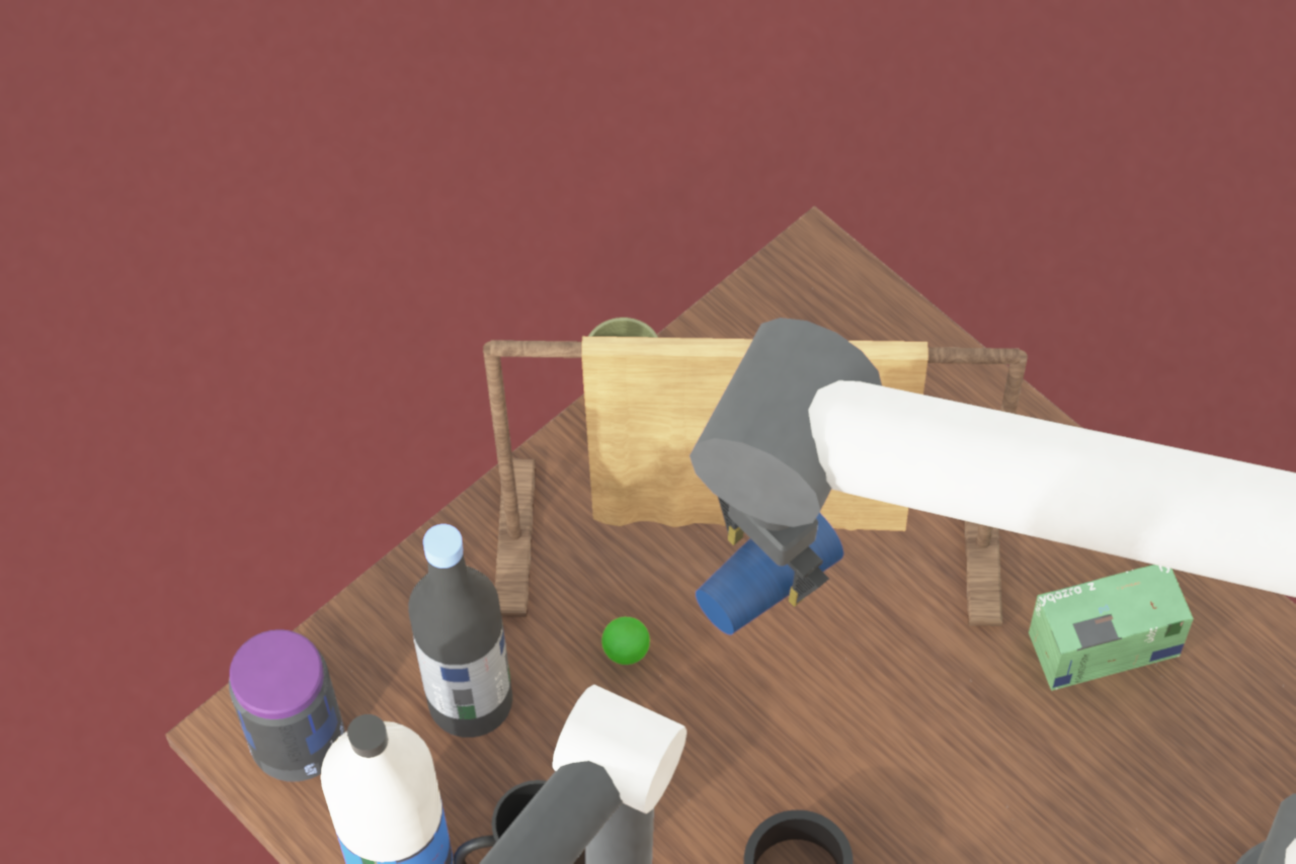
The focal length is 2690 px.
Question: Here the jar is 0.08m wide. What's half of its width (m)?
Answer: 0.04m.

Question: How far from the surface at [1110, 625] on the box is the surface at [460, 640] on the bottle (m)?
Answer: 0.56m.

